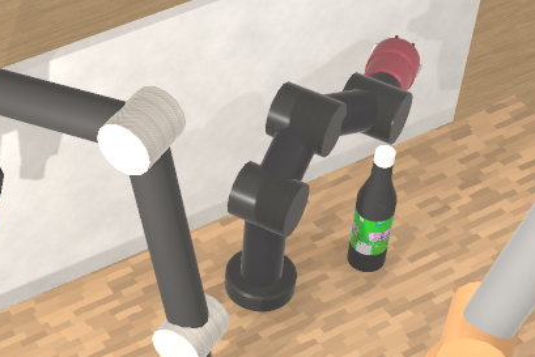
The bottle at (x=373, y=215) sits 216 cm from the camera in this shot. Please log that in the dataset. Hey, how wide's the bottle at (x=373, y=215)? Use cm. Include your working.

Distance from the camera: about 216.0 cm (as stated)
Edges: (356, 205), (394, 211)
Apparent size = sqrt((394 - 356)^2 + (211 - 205)^2) = 38 px
Focal length: about 1440 px
Real size = distance from the camera * apparent size / focal length = 216.0 * 38 / 1440 = 5.7 cm
